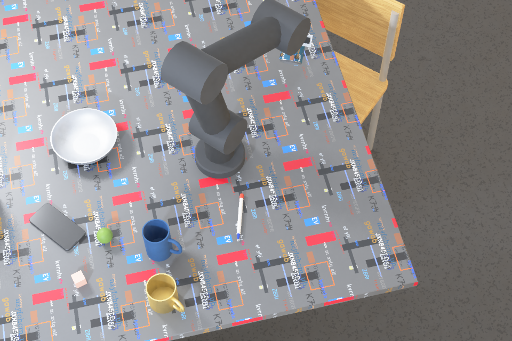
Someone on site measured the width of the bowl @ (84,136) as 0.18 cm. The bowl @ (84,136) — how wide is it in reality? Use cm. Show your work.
0.18 cm can't be right, so I'll go by the picture.
Depth: about 246.6 cm
Edges: (50, 136), (116, 136)
Size in the image = 116 - 50 = 66 px
Focal length: about 870 px
Physical size = depth * size in the image / focal length = 246.6 * 66 / 870 = 18.7 cm
